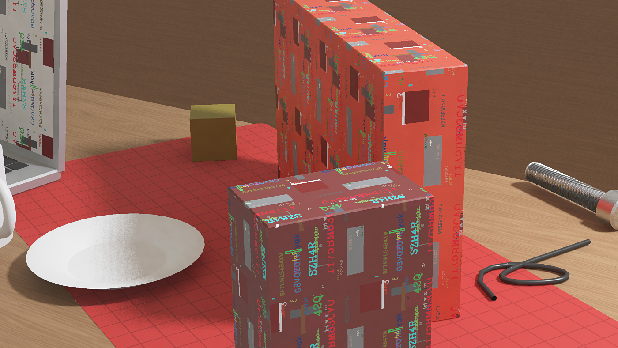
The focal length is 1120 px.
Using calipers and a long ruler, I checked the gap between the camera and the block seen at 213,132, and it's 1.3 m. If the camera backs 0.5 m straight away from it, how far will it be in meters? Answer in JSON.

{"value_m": 1.8}

